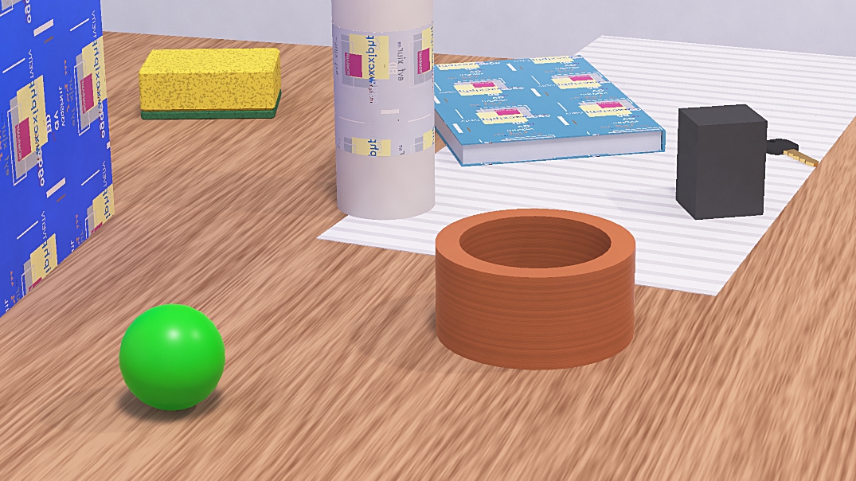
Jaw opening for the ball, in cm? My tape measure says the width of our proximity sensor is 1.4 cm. 4.8 cm
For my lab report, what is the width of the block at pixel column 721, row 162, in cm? 5.2 cm
